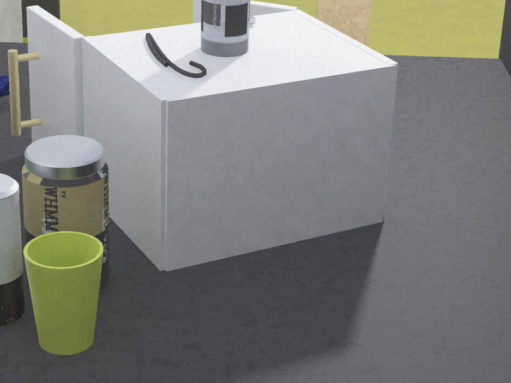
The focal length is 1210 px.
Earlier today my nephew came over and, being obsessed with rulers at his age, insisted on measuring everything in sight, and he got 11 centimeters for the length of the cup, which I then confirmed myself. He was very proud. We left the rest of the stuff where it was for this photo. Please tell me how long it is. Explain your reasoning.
True span: about 11.0 cm (as stated)
No estimate is needed, so the answer is 11.0 cm.
